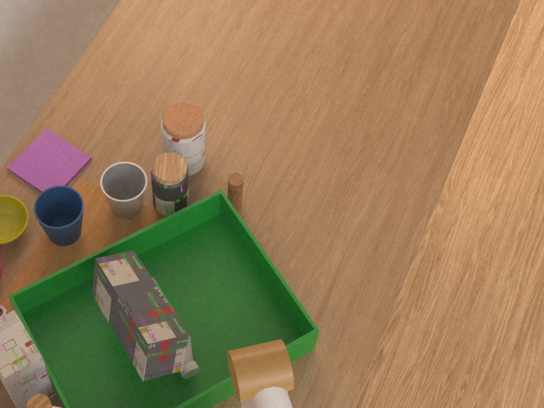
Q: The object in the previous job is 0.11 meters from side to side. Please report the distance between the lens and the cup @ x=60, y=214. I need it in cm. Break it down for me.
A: Real size ≈ 8.5 cm
Opposite edges: (35, 215), (82, 215)
Apparent size = 82 - 35 = 47 px
Focal length ≈ 970 px
Depth = focal length * real size / apparent size = 970 * 8.5 / 47 = 175.4 cm
